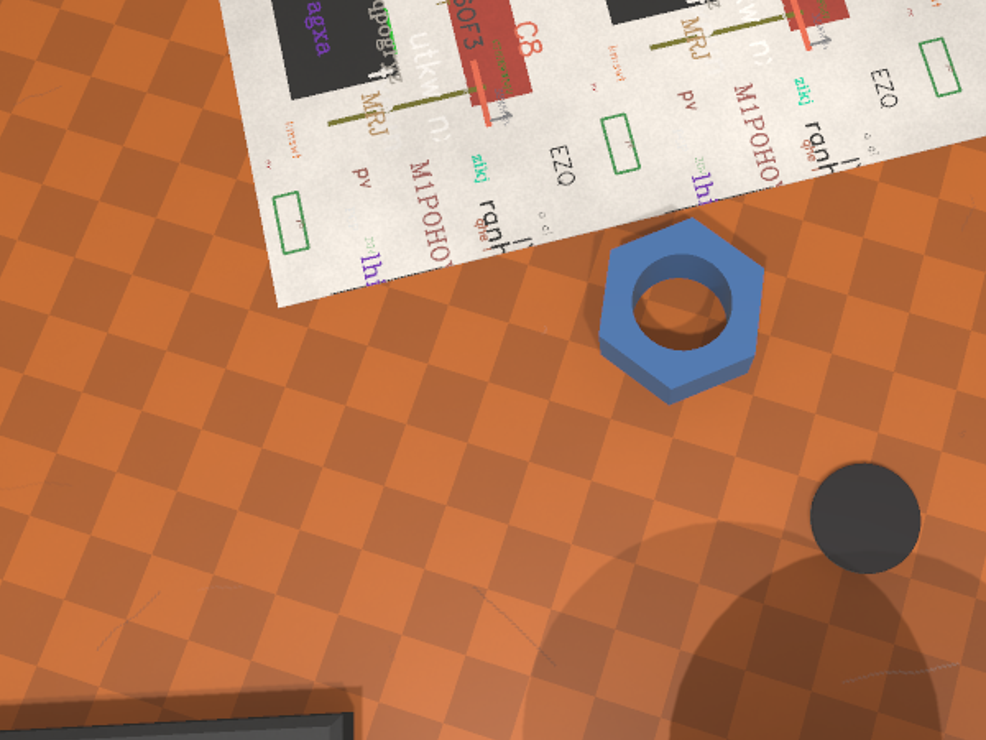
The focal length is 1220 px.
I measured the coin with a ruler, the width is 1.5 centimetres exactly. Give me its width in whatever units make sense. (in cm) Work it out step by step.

Actual span ≈ 1.5 cm (your figure)
No estimate is needed, so the answer is 1.5 cm.
